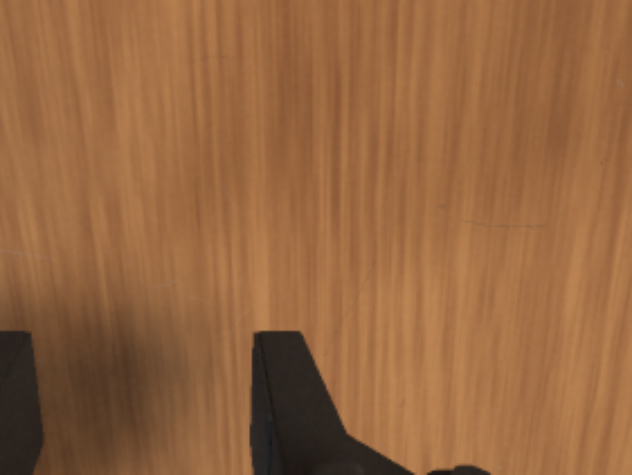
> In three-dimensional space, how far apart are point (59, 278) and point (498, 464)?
4.7 inches
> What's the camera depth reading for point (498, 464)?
6.4 inches
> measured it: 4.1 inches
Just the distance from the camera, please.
4.1 inches
